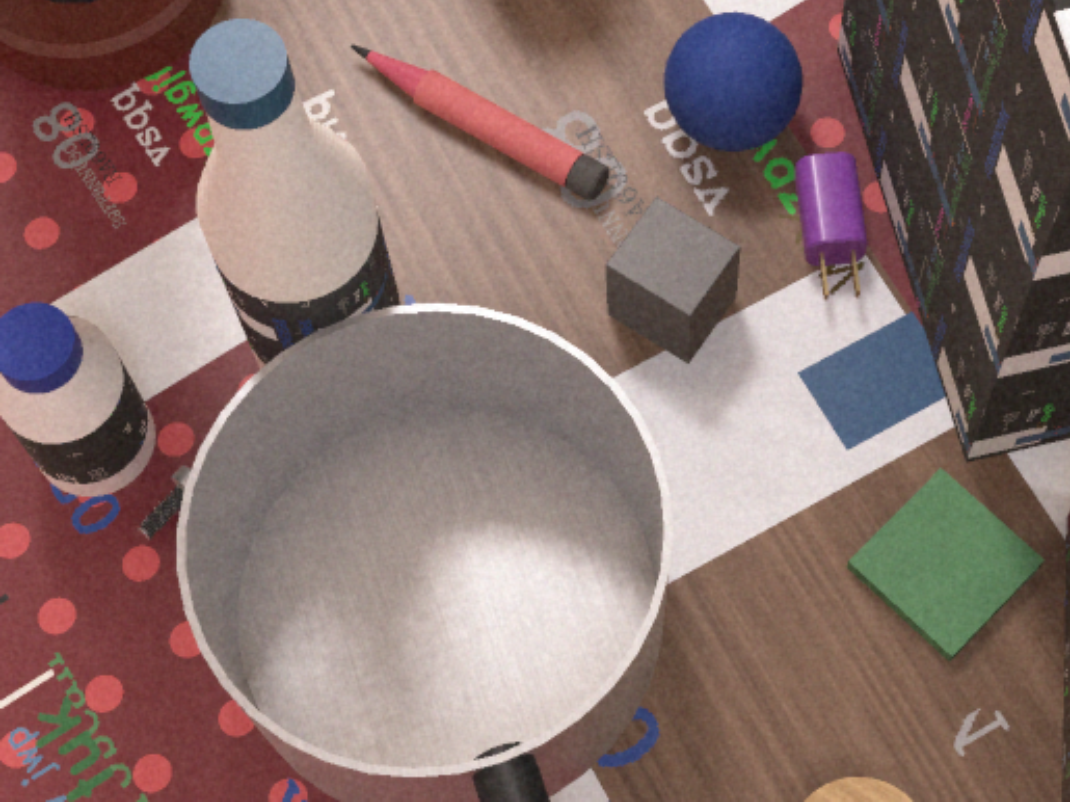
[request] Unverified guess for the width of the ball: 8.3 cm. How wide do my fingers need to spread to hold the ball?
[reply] 5.5 cm.
